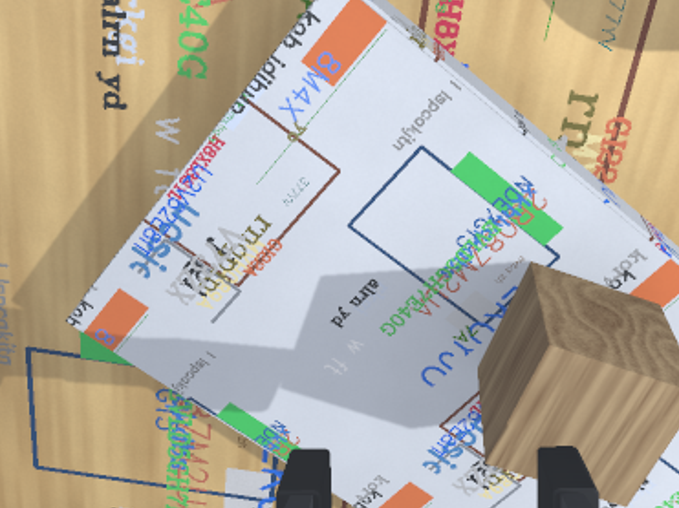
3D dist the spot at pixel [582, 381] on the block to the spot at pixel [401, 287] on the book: 0.054 m
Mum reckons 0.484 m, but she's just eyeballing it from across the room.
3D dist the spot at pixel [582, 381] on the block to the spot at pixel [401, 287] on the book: 0.054 m
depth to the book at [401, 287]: 0.206 m
